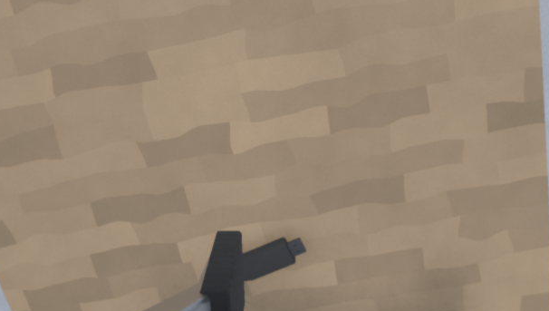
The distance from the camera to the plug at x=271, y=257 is 30 cm.
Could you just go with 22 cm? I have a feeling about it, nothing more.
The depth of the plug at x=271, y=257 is 30 cm.
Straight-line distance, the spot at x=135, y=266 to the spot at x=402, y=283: 13 cm.
